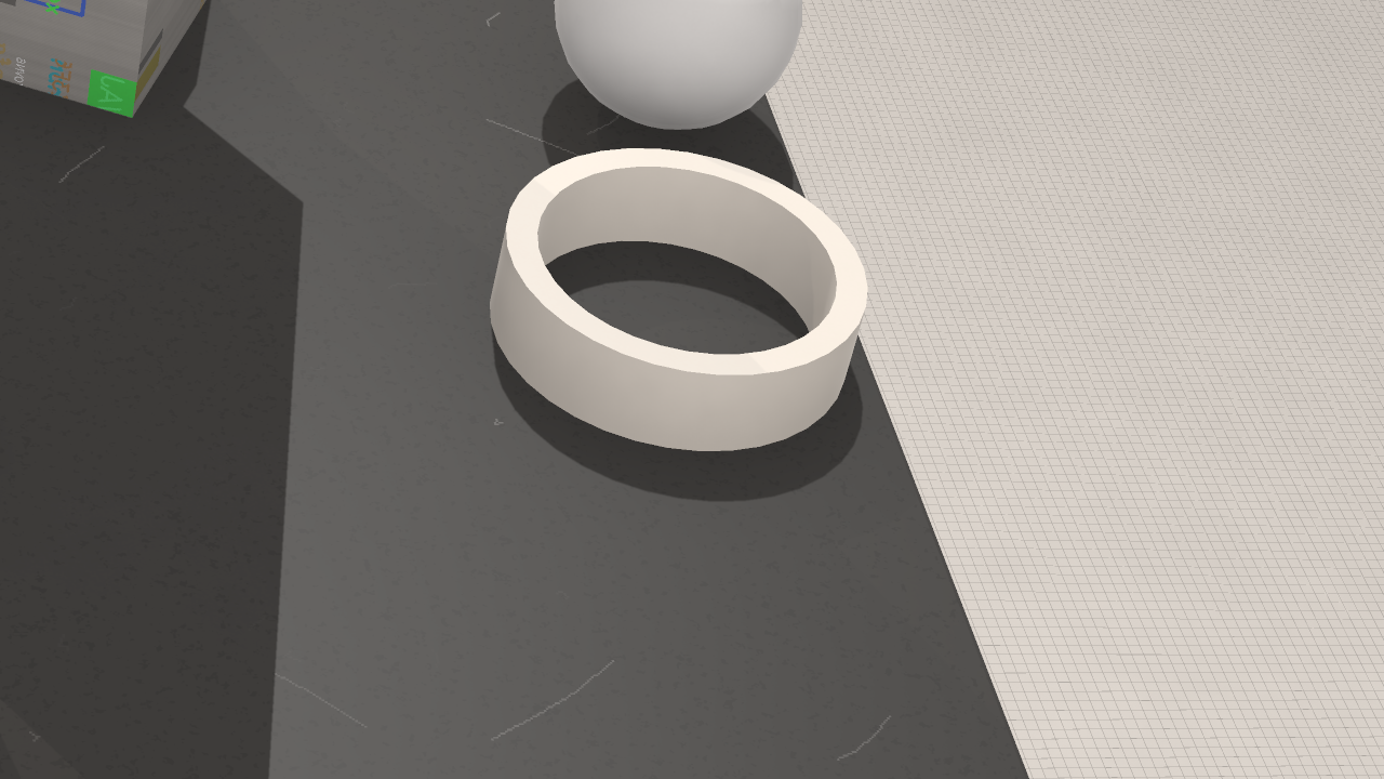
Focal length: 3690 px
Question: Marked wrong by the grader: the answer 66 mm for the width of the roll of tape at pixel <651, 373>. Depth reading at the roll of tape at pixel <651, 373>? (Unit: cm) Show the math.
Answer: True span ≈ 9.0 cm
Endpoints: (498, 260), (855, 339)
Span in the image = √((855 - 498)² + (339 - 260)²) = 366 px
Distance = focal length × true span / span in the image = 3690 × 9.0 / 366 = 90.7 cm
